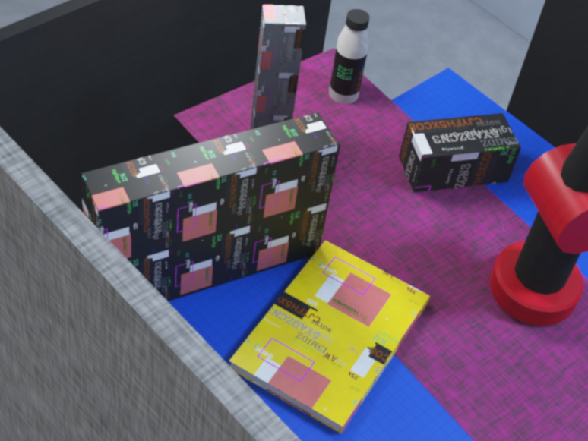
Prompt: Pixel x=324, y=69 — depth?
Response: Approximately 58.4 inches

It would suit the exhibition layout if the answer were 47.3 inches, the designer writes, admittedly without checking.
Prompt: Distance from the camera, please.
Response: Approximately 58.4 inches

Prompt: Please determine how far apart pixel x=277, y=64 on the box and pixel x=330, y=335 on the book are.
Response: Approximately 13.4 inches

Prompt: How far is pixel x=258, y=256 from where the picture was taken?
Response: Approximately 47.4 inches

